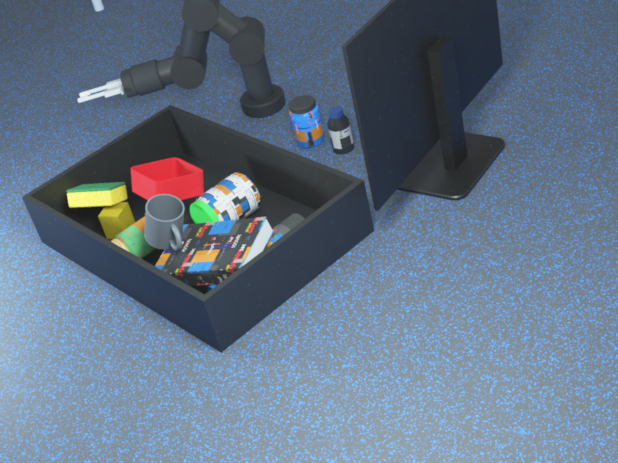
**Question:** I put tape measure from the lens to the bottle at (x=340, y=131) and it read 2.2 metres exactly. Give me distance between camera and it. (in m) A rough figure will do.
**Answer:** The stated value is 2.2 metres.

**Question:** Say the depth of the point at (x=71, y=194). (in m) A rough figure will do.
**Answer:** Depth: 2.1 metres.

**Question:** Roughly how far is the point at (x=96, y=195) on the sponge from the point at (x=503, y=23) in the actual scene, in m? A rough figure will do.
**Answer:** I get 1.1 metres.

